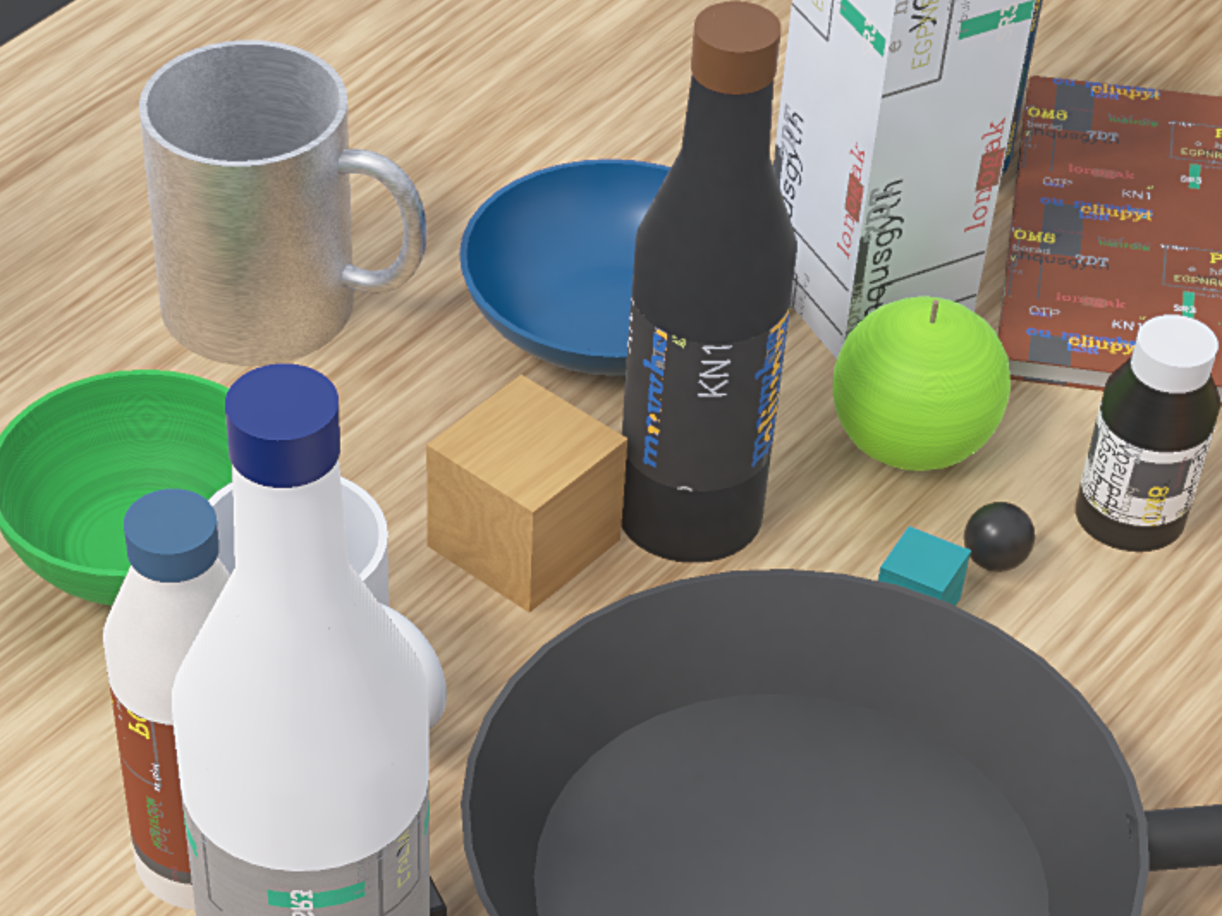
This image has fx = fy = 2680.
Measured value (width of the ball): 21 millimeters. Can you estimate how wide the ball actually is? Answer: 21 millimeters
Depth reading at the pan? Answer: It's 785 millimeters away.
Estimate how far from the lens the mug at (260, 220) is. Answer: The camera is 873 millimeters from the mug at (260, 220).
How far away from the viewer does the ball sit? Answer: It's 836 millimeters away.
